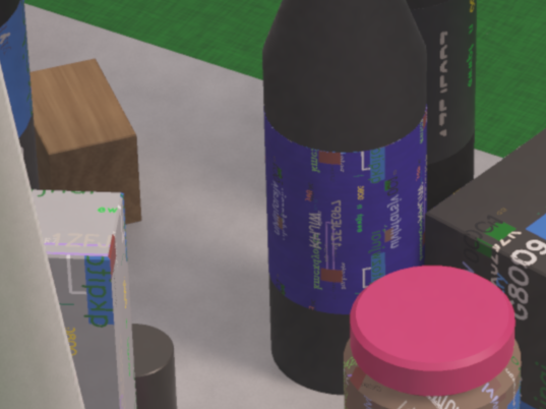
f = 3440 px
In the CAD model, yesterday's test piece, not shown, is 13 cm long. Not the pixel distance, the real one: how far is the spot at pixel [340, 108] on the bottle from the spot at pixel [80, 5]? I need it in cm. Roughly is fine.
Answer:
About 156 cm
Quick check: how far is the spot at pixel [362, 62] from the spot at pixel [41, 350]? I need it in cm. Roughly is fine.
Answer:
About 47 cm
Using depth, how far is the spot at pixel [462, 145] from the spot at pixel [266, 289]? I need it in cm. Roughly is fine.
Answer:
About 10 cm
